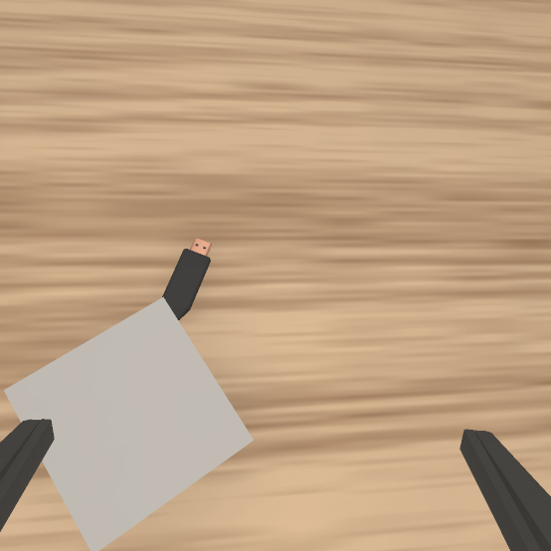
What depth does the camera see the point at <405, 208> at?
I'd estimate 24.5 cm.
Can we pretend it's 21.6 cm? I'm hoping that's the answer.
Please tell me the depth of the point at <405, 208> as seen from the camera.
Depth: 24.5 cm.
